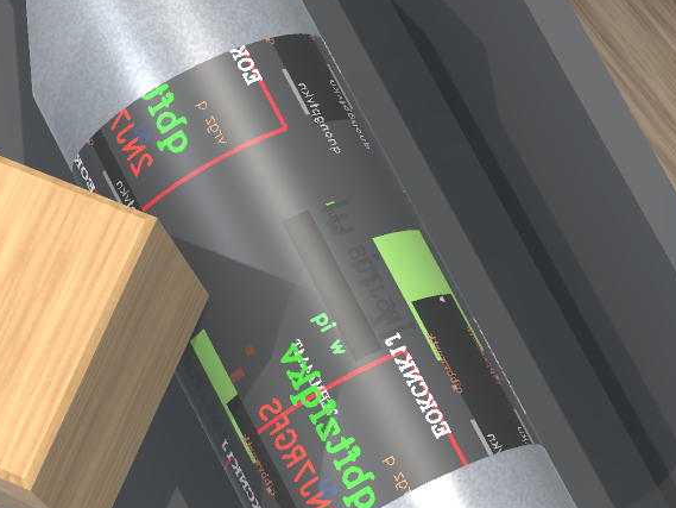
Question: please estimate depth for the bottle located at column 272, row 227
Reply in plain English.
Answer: Roughly 611 millimetres from the viewpoint.

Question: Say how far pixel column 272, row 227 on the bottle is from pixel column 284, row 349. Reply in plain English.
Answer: Around 22 millimetres, point to point.

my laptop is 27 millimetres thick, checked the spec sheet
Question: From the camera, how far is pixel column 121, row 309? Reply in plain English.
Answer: It's roughly 569 millimetres from the lens.

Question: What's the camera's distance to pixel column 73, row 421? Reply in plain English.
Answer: Estimated at 566 millimetres.

